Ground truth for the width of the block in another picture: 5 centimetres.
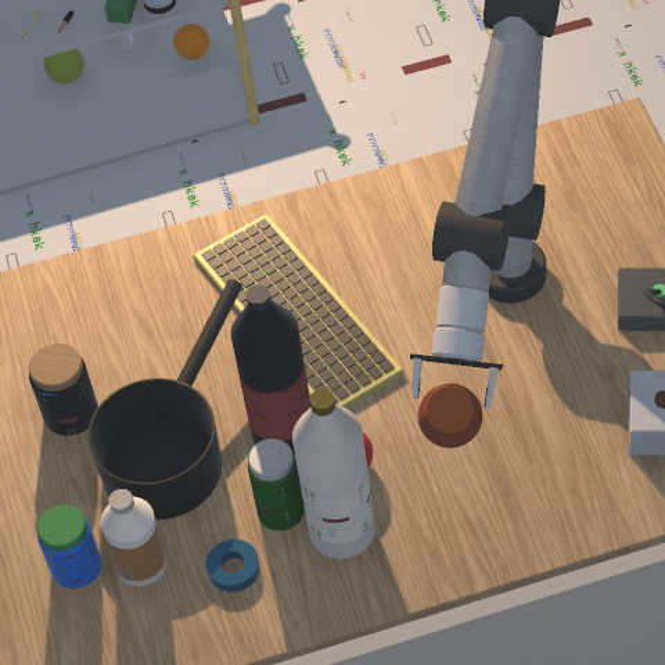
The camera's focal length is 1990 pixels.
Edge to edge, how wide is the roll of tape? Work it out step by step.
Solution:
Distance ≈ 261.4 cm
Edge pixels: (207, 572), (258, 559)
Apparent size = sqrt((258 - 207)^2 + (572 - 559)^2) = 53 px
Real size = distance * apparent size / focal length = 261.4 * 53 / 1990 = 7.0 cm
